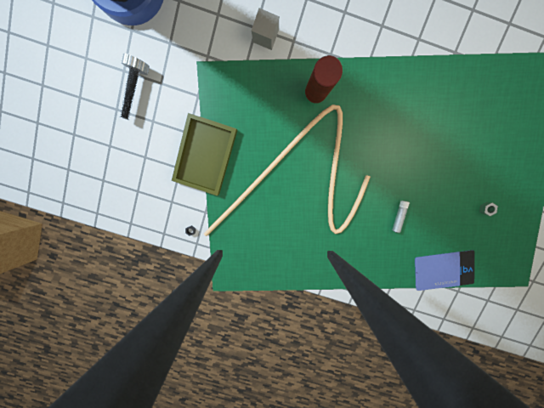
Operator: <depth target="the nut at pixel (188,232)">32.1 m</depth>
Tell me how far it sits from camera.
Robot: Roughly 32.1 centimeters. The 32.1 m figure must have the wrong number or unit.
